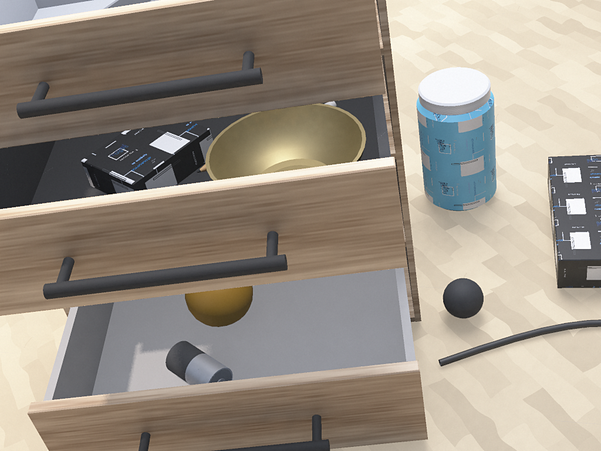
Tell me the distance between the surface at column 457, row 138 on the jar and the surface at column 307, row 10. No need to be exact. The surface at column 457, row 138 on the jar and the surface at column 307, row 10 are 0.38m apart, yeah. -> 0.38m.
